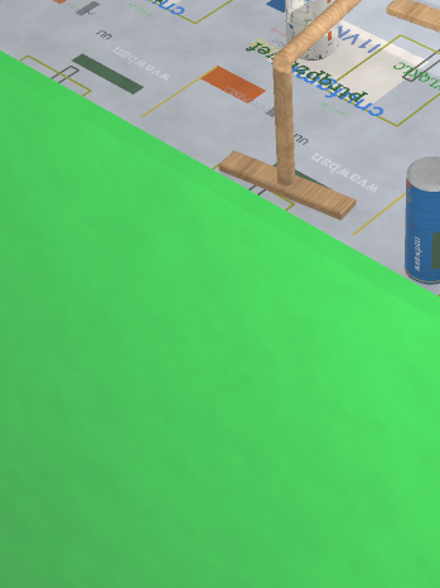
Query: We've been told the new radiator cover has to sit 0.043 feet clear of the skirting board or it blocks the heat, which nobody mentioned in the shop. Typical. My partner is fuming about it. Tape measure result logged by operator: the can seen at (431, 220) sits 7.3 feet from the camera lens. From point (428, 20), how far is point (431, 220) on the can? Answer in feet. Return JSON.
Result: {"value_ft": 1.9}
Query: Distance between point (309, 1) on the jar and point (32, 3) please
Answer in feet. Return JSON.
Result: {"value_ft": 1.6}
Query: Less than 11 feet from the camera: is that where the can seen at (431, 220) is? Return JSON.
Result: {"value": true}
